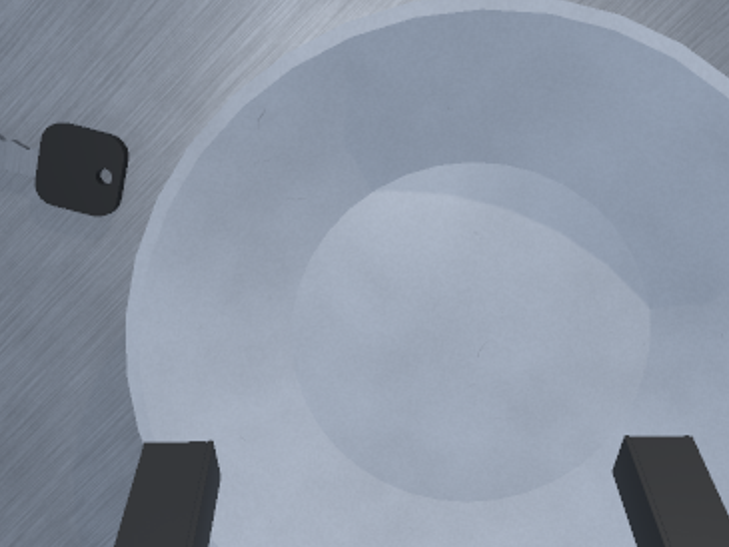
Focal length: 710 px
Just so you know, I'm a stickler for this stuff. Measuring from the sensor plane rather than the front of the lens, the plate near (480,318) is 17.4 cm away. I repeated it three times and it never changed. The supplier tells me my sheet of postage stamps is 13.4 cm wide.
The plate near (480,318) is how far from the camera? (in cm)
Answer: 17.4
